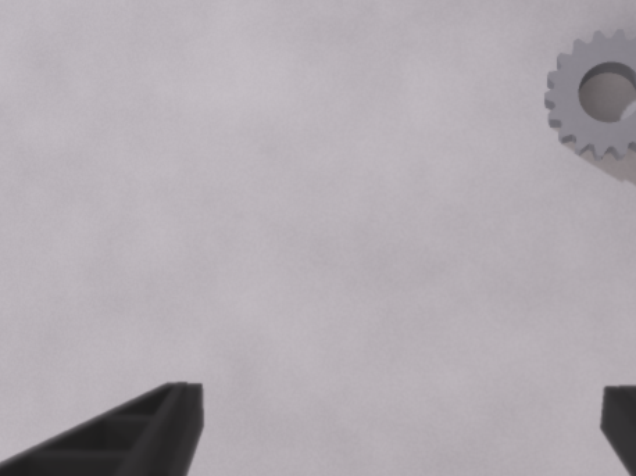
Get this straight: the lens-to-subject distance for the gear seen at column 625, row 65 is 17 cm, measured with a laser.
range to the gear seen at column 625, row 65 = 17 cm
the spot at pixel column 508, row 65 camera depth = 18.7 cm
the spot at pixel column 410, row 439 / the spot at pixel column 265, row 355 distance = 4.1 cm
